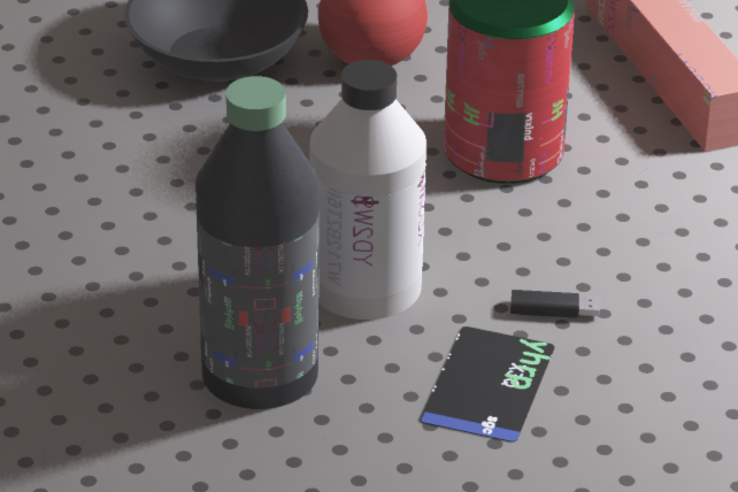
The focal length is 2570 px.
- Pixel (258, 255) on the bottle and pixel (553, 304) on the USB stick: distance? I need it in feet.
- 0.7 feet
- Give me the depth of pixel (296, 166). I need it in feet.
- 4.3 feet
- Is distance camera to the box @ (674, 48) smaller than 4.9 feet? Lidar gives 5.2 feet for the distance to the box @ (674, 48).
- no
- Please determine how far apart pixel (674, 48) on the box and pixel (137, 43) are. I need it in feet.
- 1.1 feet
